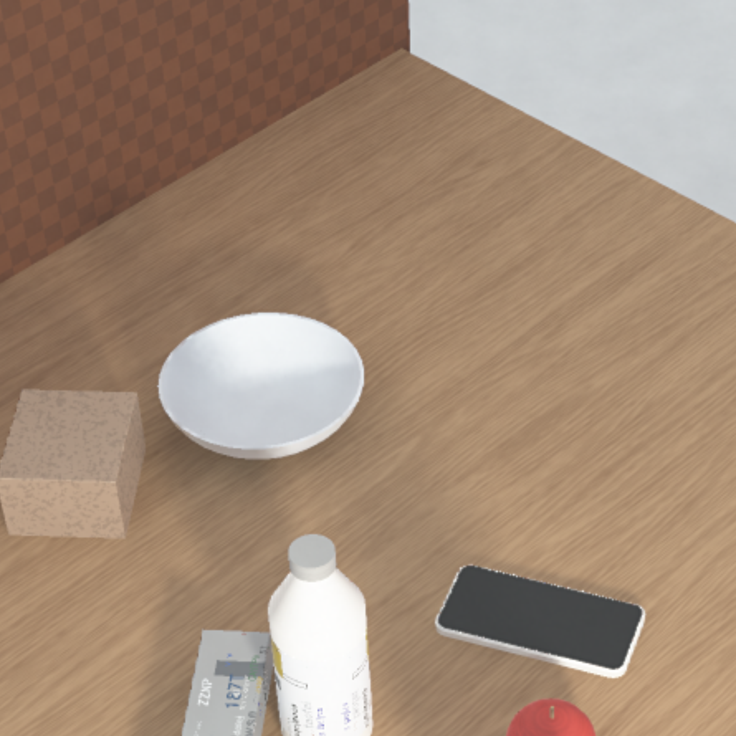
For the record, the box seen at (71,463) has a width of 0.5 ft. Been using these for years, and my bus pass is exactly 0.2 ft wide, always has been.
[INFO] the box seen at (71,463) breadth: 0.5 ft
